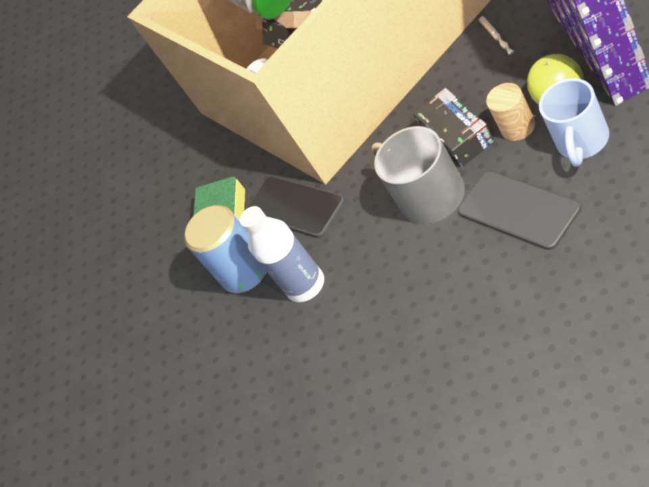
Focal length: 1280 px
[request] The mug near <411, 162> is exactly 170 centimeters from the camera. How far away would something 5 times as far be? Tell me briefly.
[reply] That comes to 850 centimeters.
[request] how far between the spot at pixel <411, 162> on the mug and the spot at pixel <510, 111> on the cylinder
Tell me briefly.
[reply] It comes to 15 centimeters.
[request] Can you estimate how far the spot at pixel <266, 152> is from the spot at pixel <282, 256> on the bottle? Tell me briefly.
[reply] 31 centimeters
